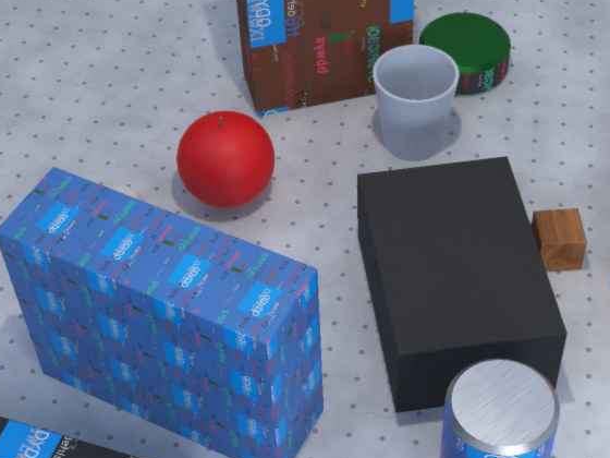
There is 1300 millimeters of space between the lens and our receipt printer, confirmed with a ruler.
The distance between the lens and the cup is 1087 millimeters.
